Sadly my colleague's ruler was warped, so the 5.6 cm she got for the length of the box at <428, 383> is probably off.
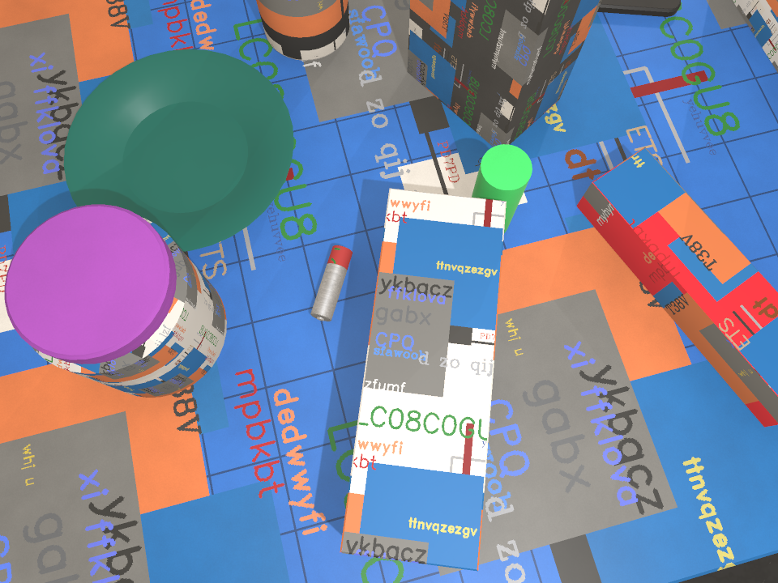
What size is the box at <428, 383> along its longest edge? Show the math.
Distance: about 34.9 cm
Opposite edges: (409, 561), (457, 196)
Span in the image = sqrt((457 - 409)^2 + (561 - 196)^2) = 368 px
Focal length: about 650 px
Real span = distance * span in the image / focal length = 34.9 * 368 / 650 = 19.8 cm
